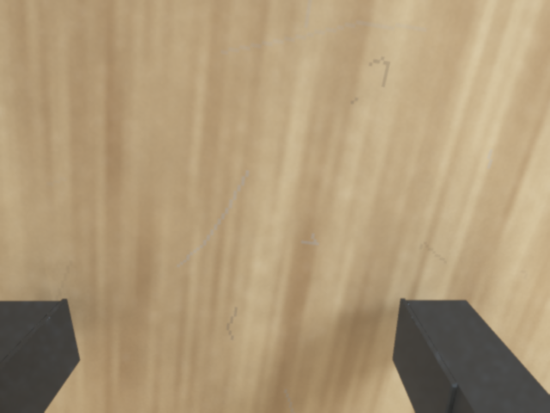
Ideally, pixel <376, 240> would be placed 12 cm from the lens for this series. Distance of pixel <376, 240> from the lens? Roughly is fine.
9 cm.
